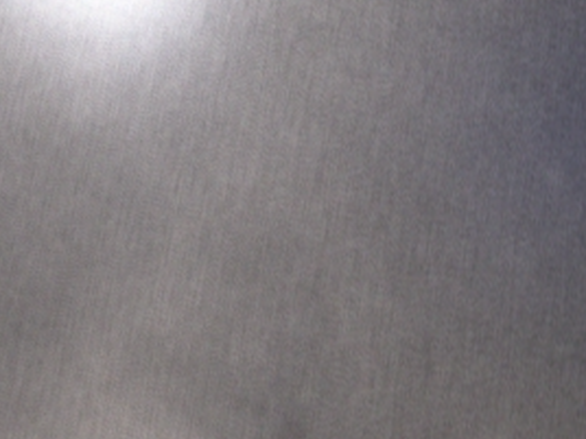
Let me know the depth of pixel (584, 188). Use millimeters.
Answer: 241 millimetres
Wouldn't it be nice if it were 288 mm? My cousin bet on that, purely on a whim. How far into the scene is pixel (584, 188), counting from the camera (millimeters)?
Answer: 241 millimetres
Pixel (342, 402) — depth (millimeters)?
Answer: 226 millimetres
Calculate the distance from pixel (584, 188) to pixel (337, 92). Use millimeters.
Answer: 101 millimetres
